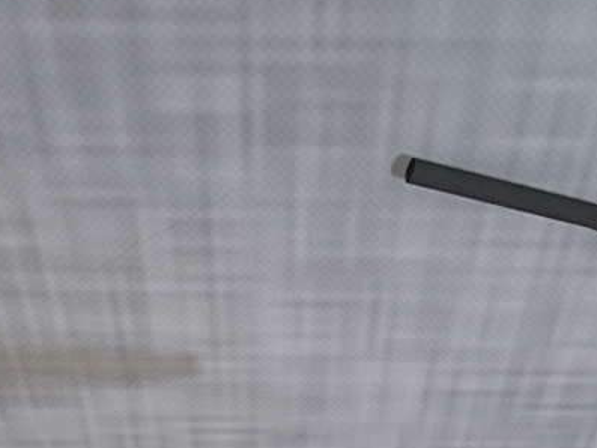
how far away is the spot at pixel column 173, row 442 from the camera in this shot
15.3 cm
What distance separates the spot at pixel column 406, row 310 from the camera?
13.7 cm
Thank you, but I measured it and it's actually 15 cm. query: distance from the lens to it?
15 cm
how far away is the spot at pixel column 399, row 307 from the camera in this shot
15 cm
